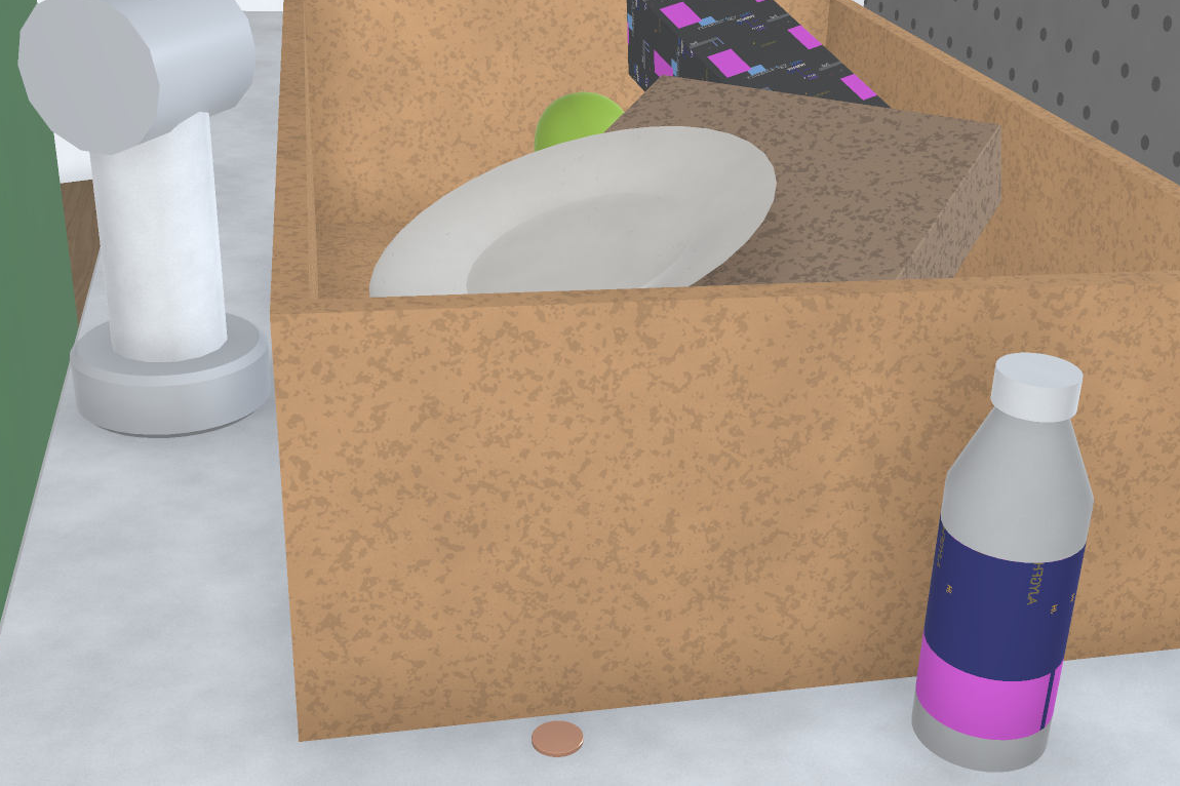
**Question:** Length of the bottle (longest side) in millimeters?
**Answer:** 159

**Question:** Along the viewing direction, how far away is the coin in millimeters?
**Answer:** 549

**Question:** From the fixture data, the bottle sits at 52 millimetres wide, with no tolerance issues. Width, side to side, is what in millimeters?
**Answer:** 52

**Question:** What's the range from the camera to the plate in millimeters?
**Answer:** 684

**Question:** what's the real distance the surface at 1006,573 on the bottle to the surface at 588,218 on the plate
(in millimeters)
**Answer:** 272

